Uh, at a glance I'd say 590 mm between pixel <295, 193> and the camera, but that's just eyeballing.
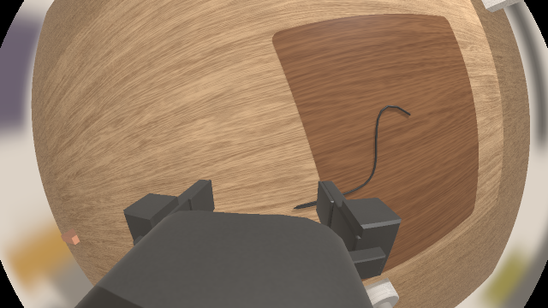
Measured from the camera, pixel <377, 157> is 220 mm away.
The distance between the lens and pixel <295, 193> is 234 mm.
